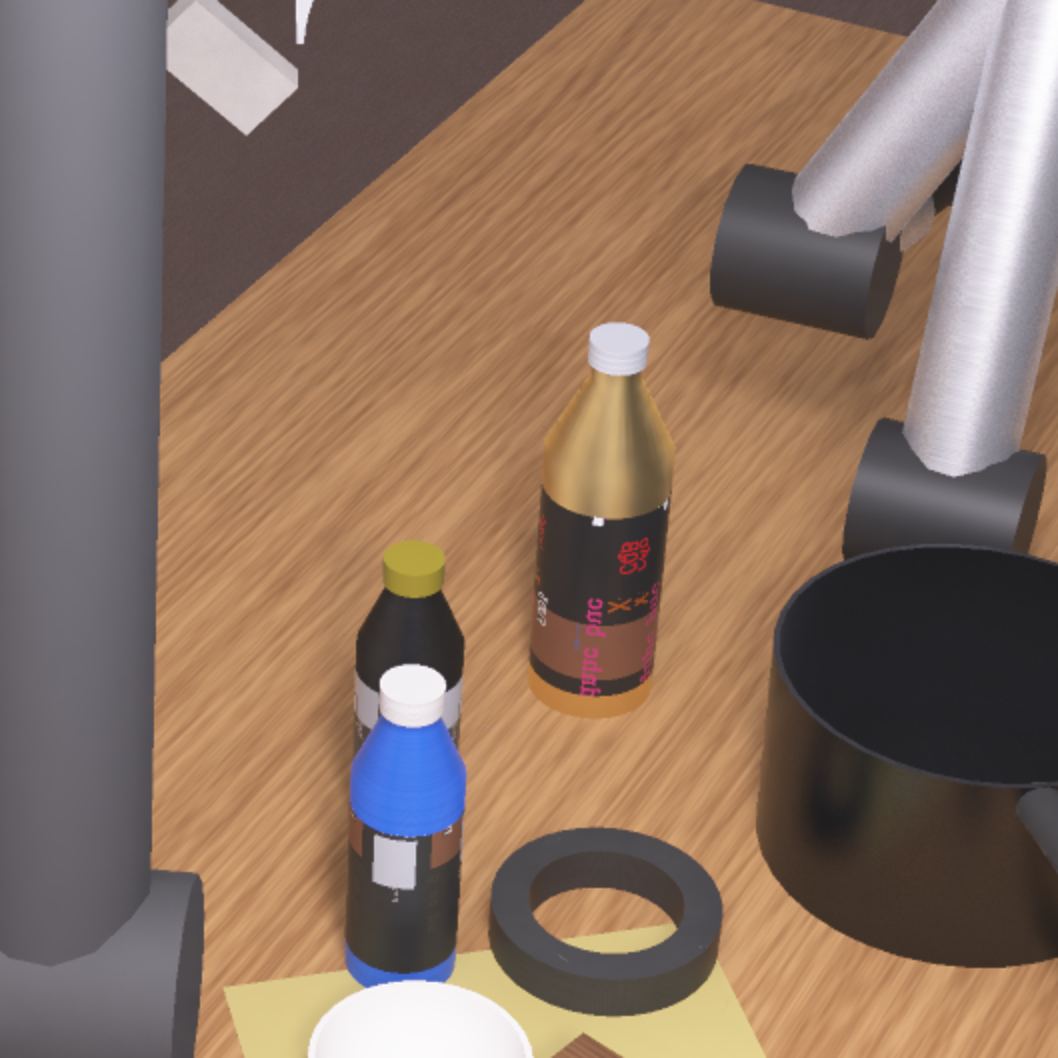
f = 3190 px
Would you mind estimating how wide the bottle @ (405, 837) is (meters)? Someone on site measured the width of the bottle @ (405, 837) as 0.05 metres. 0.05 metres
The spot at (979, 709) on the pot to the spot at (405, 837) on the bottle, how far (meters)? 0.37 metres
